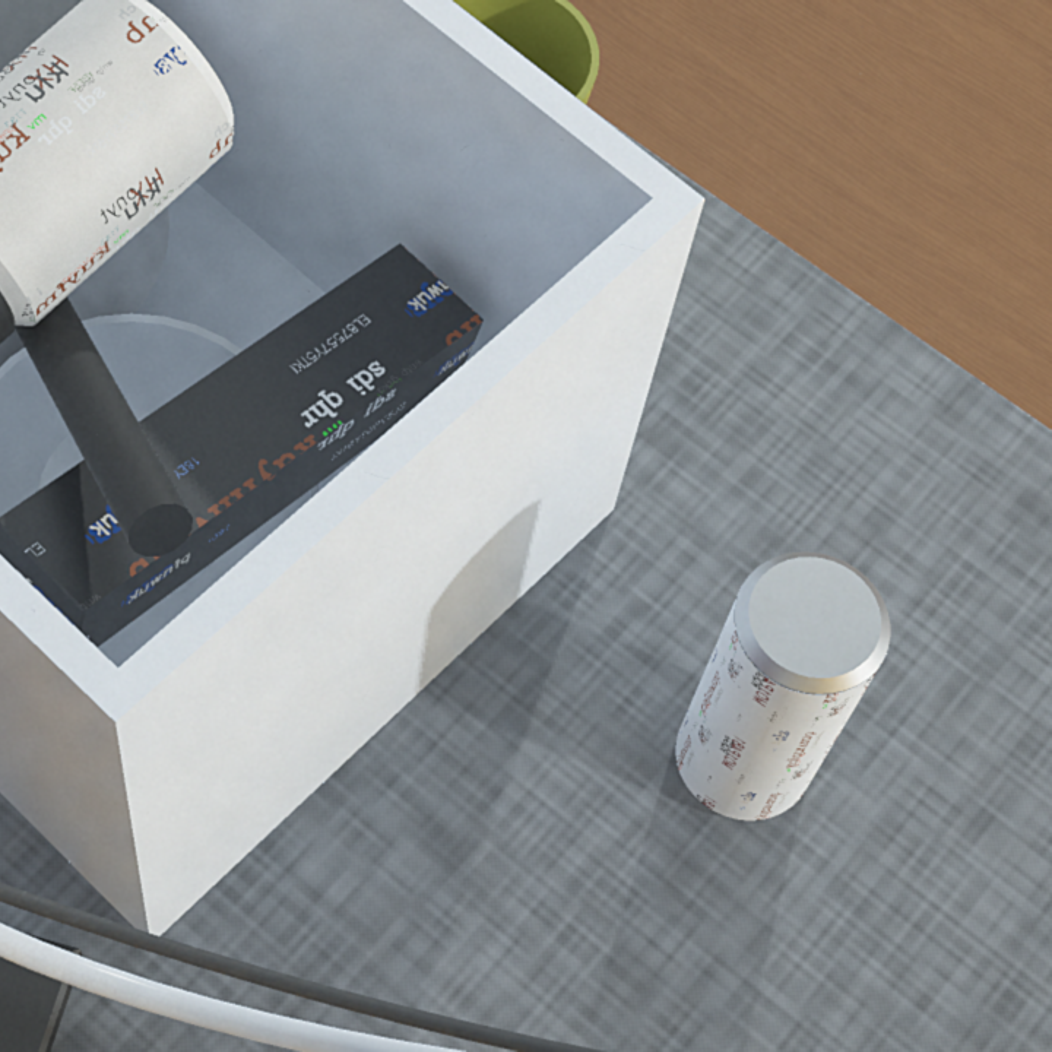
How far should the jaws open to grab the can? 52mm.
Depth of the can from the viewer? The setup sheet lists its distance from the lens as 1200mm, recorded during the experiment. 1200mm.
